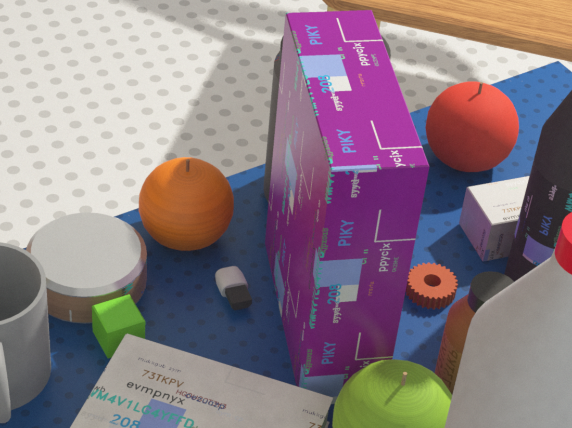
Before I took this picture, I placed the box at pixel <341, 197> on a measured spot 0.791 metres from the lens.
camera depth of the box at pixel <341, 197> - 0.791 metres.
